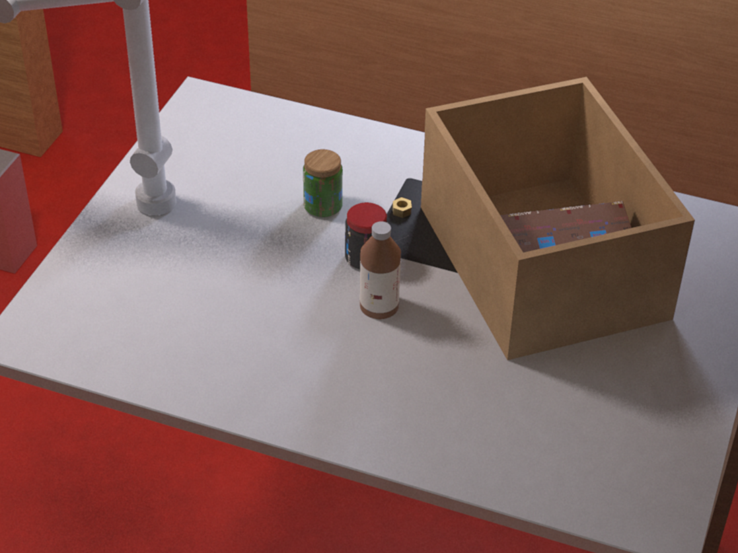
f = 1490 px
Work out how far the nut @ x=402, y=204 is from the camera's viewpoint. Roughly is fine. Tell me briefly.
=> Seen from the camera, the nut @ x=402, y=204 lies at a depth of 9ft.
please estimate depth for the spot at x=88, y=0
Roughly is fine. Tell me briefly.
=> The spot at x=88, y=0 has a depth from the camera of 8ft.
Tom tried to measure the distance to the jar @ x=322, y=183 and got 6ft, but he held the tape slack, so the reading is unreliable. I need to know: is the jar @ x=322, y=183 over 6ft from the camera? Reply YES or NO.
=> YES
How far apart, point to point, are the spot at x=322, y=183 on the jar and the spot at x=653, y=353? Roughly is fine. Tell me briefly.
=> Going straight from the spot at x=322, y=183 on the jar to the spot at x=653, y=353 covers 2ft.
